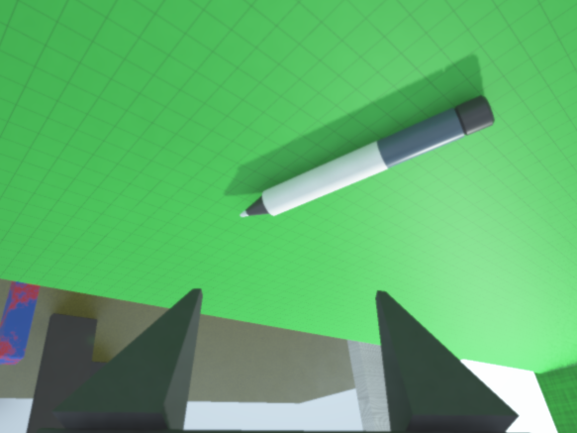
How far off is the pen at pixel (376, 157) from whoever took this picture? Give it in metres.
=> 0.144
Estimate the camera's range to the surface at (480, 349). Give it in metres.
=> 0.481
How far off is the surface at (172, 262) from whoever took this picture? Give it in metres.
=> 0.214
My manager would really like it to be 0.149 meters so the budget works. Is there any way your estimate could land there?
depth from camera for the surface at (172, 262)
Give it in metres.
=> 0.214
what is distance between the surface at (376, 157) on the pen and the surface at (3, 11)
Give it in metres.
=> 0.111
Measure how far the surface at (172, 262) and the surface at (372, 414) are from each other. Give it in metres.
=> 1.853
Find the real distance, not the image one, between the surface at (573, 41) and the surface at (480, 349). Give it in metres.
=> 0.44
